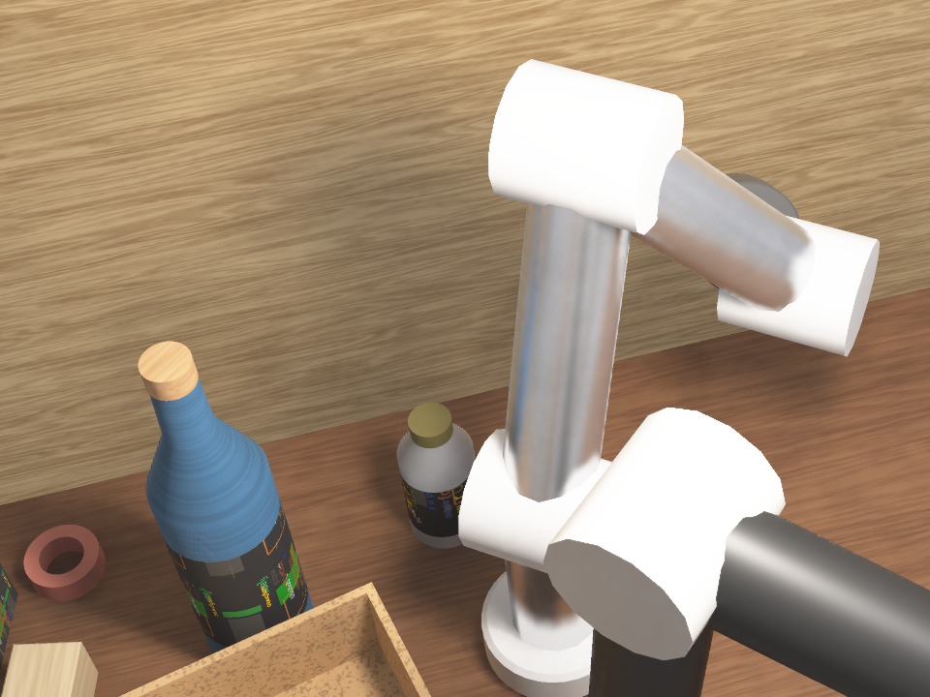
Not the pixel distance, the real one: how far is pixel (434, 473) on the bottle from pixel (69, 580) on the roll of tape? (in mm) My estimate is 277 mm.
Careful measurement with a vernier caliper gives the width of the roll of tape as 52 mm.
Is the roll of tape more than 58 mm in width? no
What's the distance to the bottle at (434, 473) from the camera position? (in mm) It's 1107 mm away.
